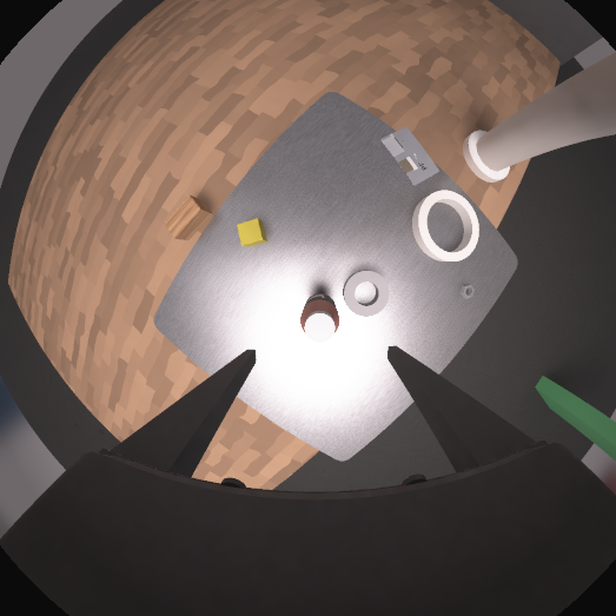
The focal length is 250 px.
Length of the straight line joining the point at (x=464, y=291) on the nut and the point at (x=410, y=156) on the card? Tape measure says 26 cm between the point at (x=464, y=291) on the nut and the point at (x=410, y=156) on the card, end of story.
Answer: 26 cm
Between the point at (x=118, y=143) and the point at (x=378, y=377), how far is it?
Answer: 77.9 cm
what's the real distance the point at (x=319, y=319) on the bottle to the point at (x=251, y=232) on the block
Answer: 17.7 cm
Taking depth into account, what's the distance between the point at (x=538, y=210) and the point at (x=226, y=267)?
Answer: 216 cm
